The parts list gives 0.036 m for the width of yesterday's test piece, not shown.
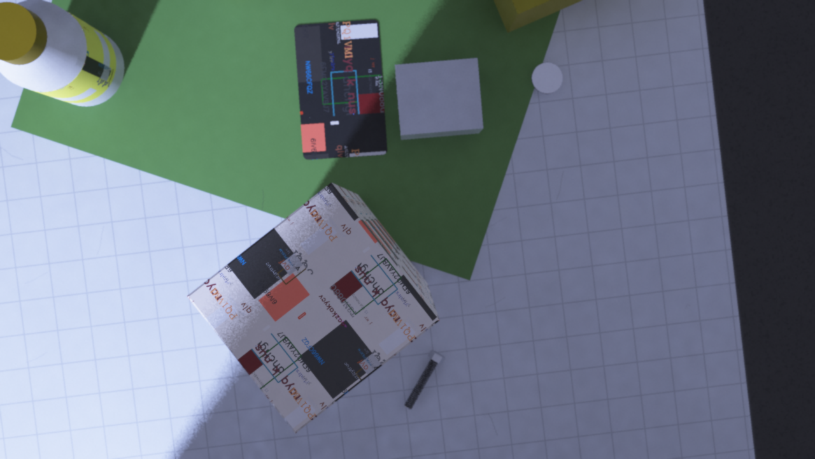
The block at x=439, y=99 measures 0.049 m across.
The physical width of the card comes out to 0.054 m.
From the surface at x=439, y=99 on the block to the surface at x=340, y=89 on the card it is 0.069 m.
